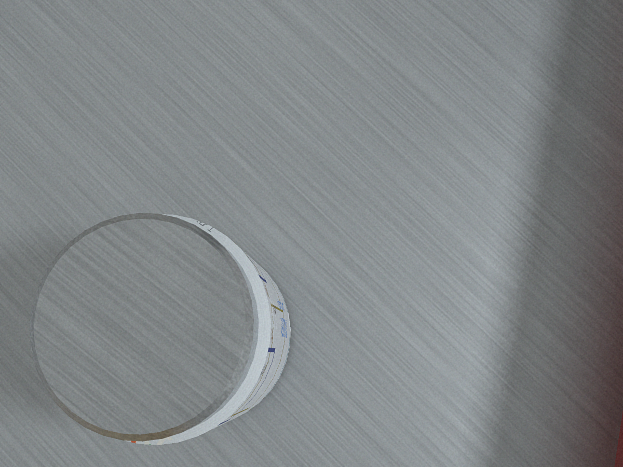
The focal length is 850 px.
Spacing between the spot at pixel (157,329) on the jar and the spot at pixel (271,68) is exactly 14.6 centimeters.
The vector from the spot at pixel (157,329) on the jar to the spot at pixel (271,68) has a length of 14.6 centimeters.
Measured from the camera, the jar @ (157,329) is 23.2 centimeters away.
